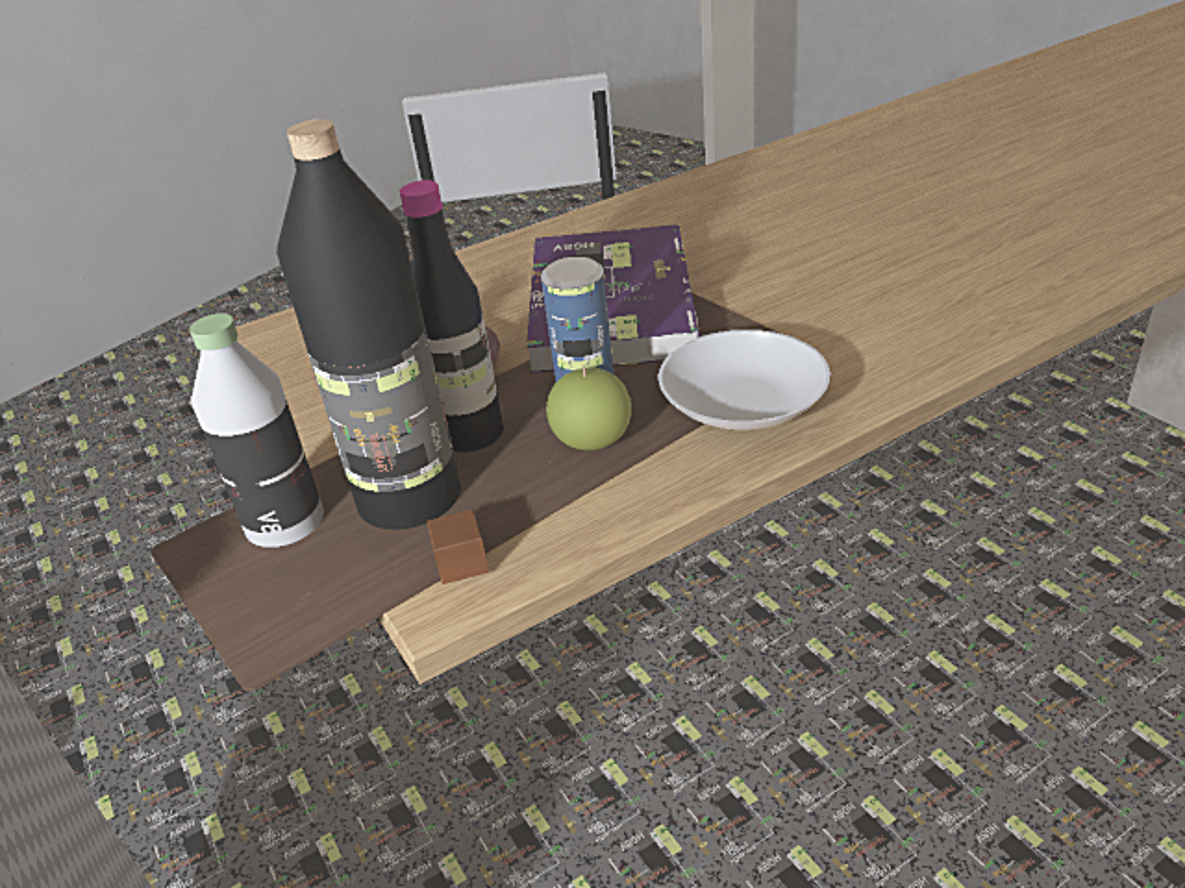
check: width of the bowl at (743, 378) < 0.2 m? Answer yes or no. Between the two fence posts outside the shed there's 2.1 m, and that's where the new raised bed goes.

Yes

